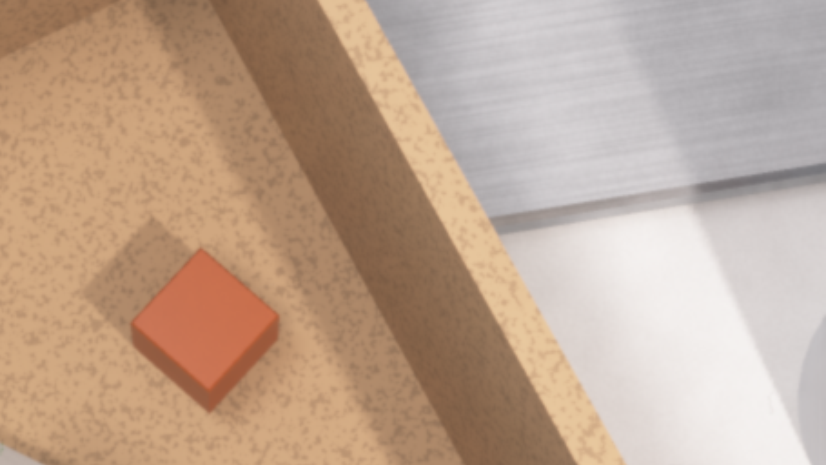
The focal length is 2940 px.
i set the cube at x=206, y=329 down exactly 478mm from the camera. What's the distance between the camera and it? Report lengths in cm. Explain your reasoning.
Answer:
Distance ~ 47.8 cm (from the question)
So the depth is 47.8 cm.
